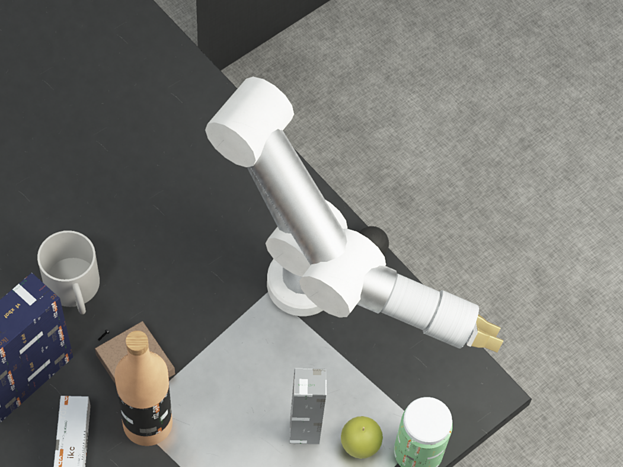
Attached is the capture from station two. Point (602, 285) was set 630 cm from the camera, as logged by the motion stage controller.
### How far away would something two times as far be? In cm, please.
1260

